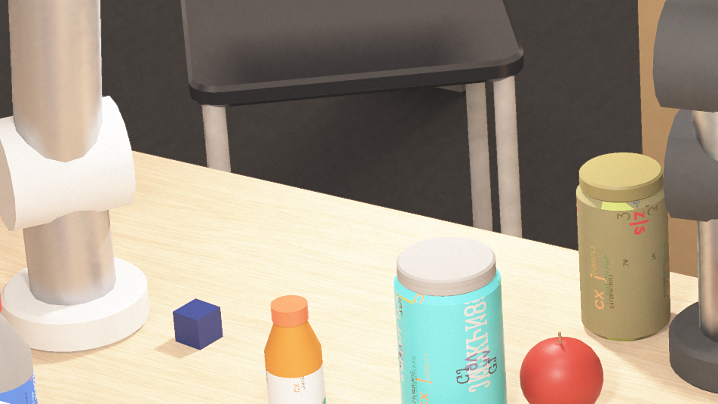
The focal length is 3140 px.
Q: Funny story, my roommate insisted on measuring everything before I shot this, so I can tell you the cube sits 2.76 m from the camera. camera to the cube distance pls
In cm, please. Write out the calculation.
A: Distance ≈ 276.0 cm (your figure)
So the depth is 276.0 cm.
